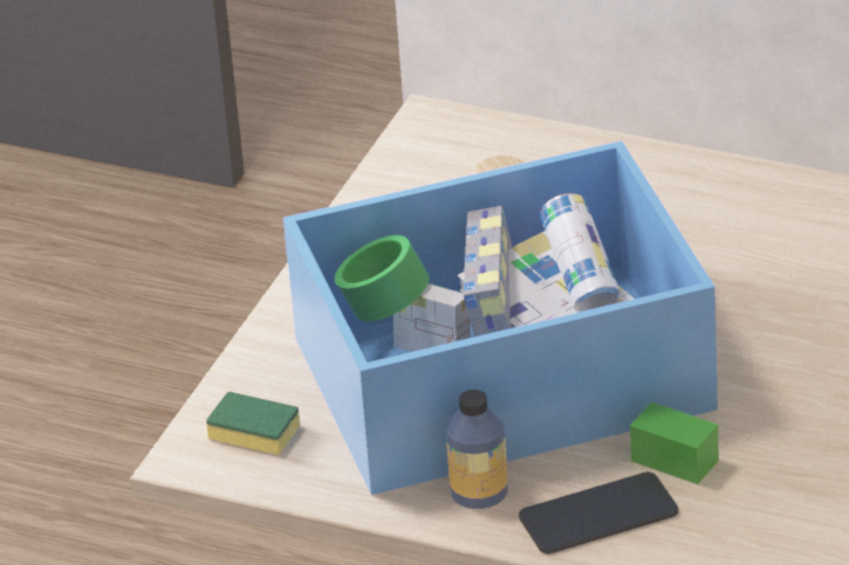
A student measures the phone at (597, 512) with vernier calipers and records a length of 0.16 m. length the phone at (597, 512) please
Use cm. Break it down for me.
Physical span = 16.0 cm (as stated)
No estimate is needed, so the answer is 16.0 cm.
